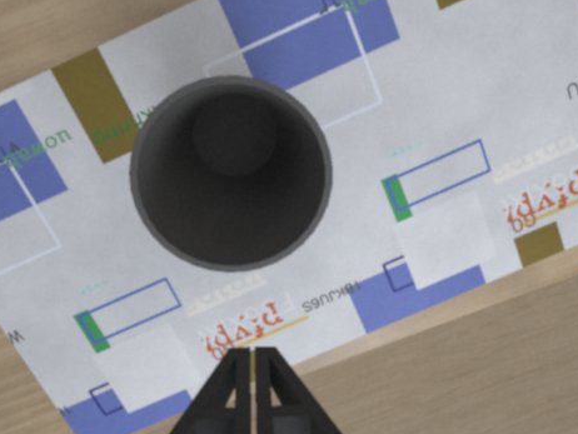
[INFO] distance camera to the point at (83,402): 35.2 centimeters.
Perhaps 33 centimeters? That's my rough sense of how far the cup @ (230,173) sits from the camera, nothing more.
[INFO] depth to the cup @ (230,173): 30.7 centimeters.
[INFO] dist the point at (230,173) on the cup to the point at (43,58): 12.5 centimeters.
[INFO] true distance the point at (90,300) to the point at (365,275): 18.1 centimeters.
